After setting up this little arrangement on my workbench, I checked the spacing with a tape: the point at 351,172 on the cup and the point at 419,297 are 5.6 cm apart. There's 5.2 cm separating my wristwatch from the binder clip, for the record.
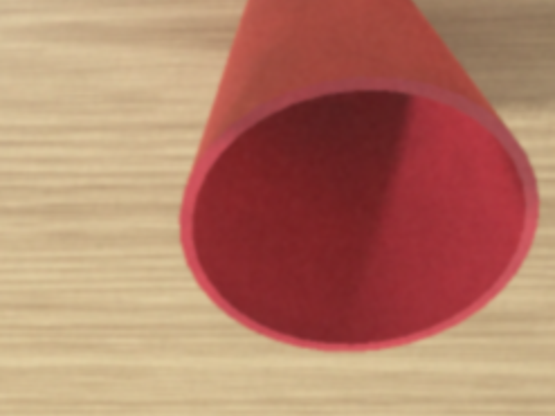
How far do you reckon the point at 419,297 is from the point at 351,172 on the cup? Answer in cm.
5.6 cm
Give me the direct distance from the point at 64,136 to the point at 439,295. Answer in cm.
Approximately 15.5 cm
